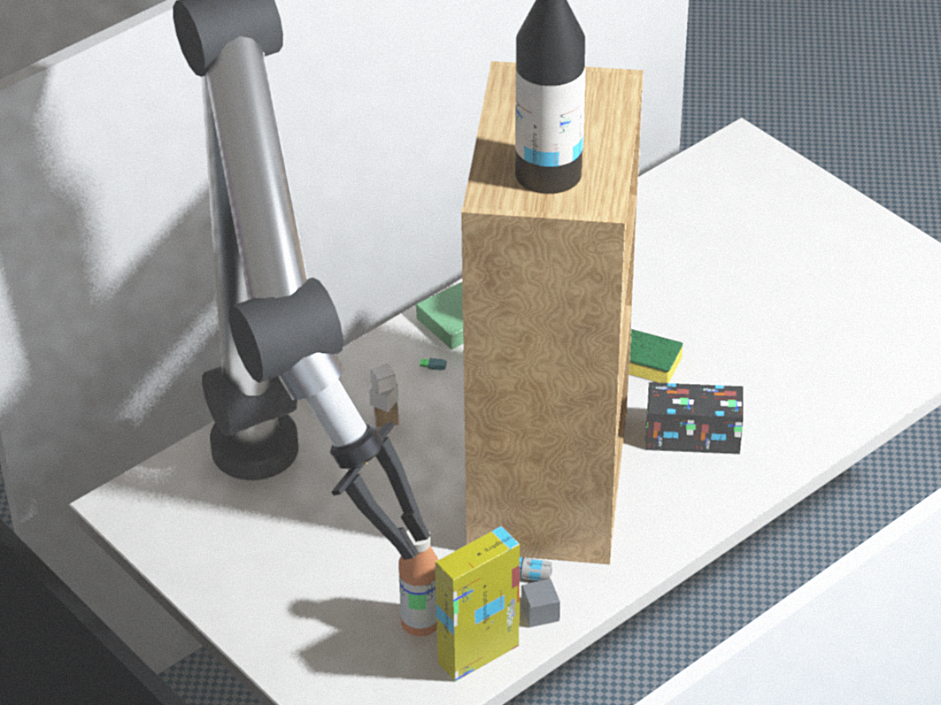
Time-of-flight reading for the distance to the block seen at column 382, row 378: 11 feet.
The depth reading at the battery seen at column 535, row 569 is 10 feet.
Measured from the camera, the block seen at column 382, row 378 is 11 feet away.
